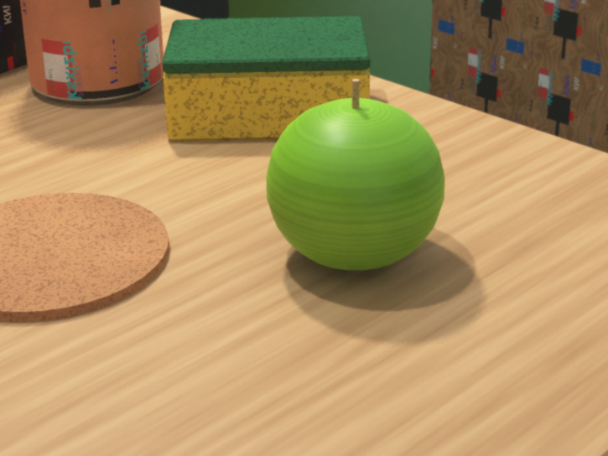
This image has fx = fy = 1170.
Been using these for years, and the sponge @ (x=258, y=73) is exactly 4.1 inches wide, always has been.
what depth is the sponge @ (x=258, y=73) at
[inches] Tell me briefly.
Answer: The camera is 23.4 inches from the sponge @ (x=258, y=73).
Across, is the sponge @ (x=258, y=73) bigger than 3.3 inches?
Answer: yes
